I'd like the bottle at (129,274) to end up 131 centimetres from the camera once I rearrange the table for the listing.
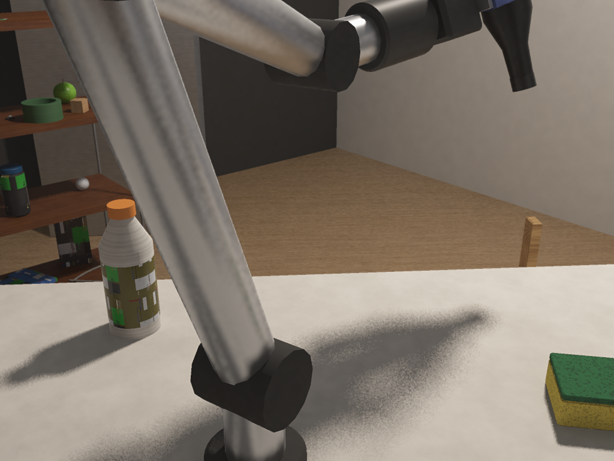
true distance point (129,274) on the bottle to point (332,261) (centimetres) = 206
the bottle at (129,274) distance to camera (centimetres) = 72
